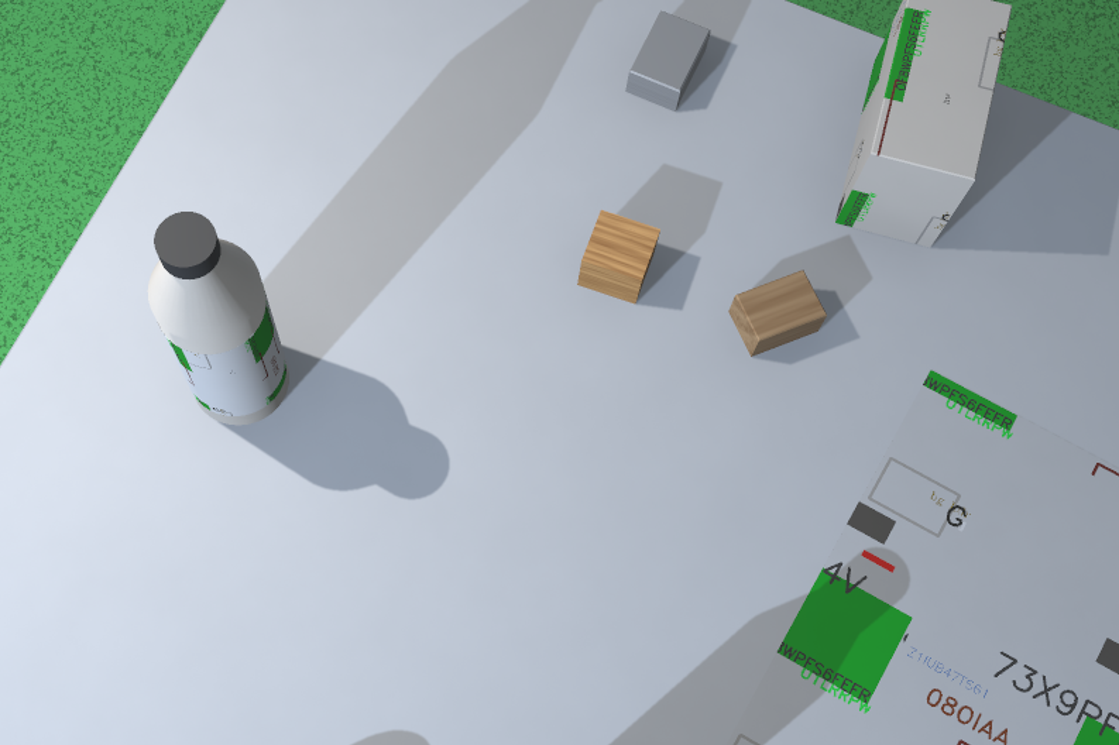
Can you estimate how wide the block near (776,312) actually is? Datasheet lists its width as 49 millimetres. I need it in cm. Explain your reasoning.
True size ≈ 4.9 cm (your figure)
Answer: 4.9 cm
